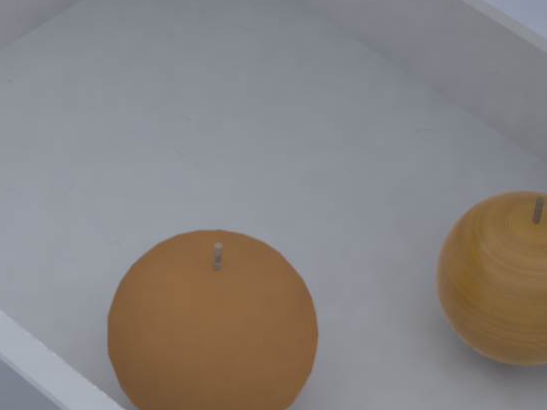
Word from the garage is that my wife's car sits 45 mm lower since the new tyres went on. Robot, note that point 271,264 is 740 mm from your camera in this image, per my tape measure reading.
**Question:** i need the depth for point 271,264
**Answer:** 740 mm

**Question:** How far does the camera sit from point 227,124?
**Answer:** 870 mm

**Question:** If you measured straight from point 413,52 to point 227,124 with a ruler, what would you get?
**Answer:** 78 mm

